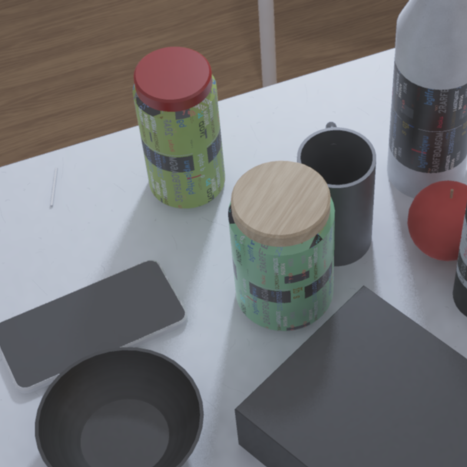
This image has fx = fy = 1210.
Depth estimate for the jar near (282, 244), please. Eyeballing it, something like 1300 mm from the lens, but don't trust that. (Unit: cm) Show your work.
Actual size ~ 8.4 cm
Endpoints: (231, 245), (333, 245)
Size in the image = 333 - 231 = 102 px
Distance from the camera = focal length * actual size / size in the image = 1210 * 8.4 / 102 = 99.6 cm
